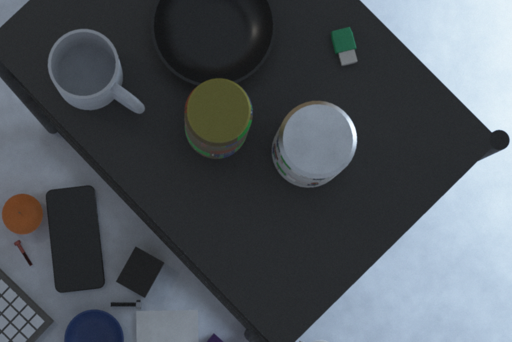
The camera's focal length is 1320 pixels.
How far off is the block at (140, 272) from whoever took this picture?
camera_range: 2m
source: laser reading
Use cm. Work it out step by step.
Depth: about 200.0 cm (your figure)
So the depth is 200.0 cm.
